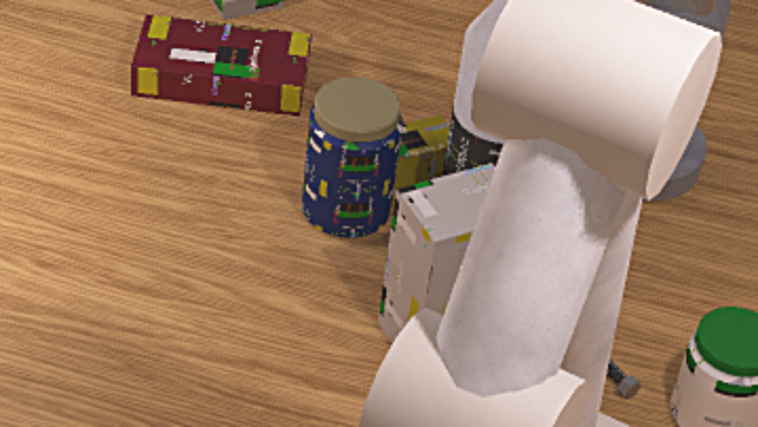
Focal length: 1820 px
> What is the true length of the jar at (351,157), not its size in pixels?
0.15 m
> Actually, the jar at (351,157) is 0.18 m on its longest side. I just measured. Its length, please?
0.18 m
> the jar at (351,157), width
0.1 m
